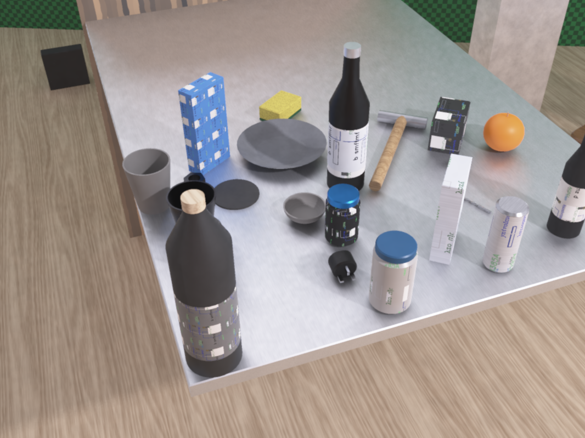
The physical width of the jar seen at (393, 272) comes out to 7 centimeters.
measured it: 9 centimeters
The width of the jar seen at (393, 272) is 9 centimeters.
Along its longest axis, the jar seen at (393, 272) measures 18 centimeters.
